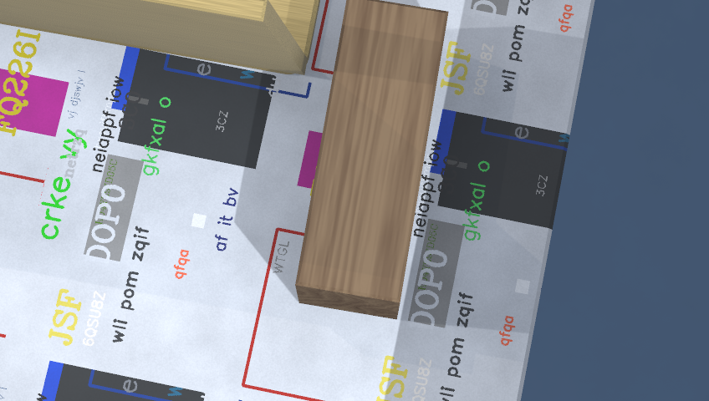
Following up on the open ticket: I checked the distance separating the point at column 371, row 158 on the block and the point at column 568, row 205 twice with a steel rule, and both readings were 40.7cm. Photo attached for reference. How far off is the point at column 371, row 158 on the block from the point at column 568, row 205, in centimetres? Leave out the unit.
40.7
